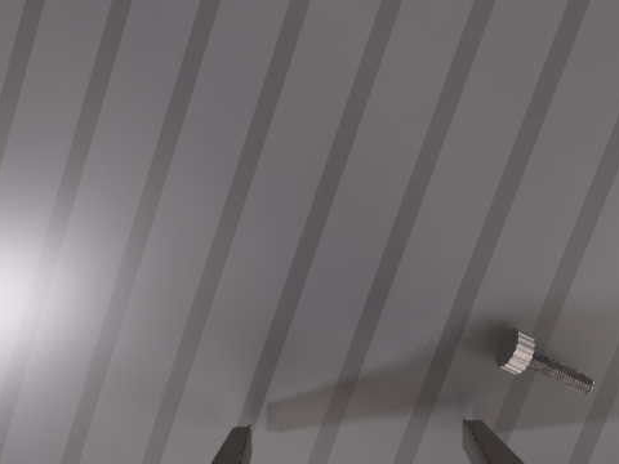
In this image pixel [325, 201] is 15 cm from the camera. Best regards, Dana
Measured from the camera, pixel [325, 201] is 15 cm away.
